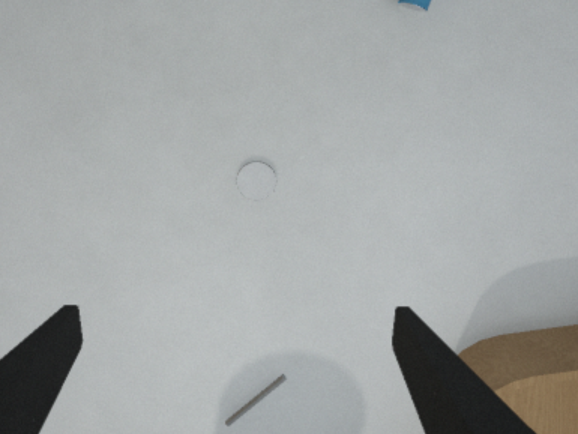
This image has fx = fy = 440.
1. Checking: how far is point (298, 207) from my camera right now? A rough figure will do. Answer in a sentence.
I'd say 25 cm.
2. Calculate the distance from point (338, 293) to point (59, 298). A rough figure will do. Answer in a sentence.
It comes to 16 cm.
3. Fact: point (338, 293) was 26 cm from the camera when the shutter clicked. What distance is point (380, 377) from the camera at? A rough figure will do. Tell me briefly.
Depth: 28 cm.
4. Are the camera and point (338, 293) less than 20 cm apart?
no
